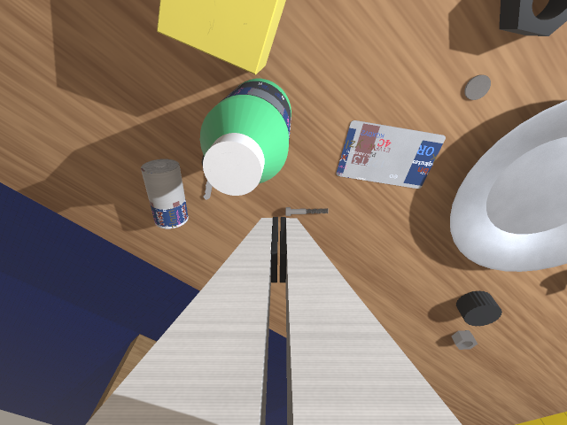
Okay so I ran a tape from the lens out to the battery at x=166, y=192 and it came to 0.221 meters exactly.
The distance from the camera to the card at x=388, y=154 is 0.222 meters.
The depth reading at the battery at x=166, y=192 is 0.221 meters.
